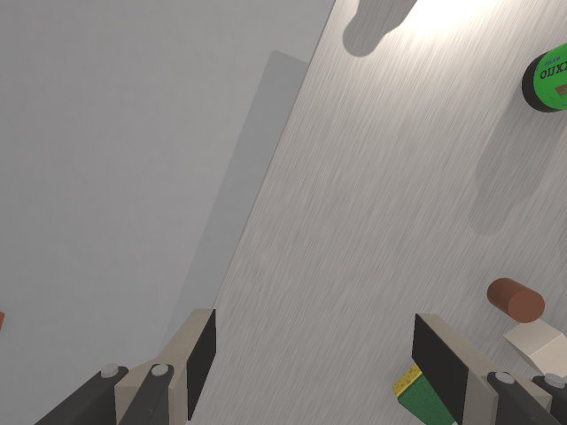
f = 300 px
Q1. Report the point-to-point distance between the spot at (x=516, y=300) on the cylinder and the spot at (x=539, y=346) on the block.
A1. 51 mm.

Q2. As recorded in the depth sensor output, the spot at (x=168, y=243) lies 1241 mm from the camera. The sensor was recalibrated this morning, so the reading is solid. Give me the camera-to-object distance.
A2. 1241 mm.

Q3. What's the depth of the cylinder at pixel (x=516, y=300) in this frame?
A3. 264 mm.

